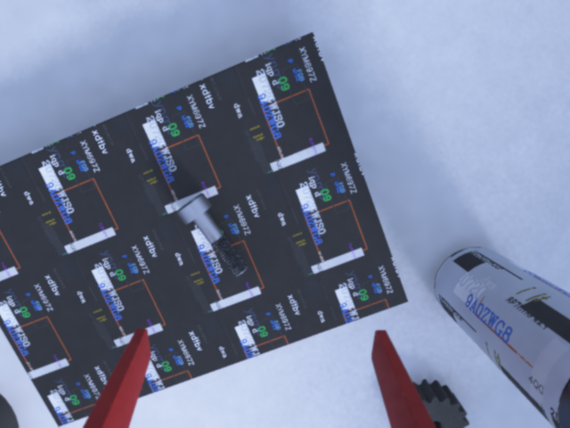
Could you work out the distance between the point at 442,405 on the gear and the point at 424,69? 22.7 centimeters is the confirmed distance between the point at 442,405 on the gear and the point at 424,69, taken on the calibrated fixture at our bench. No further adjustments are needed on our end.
22.7 centimeters
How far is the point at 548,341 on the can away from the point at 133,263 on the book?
21.9 centimeters
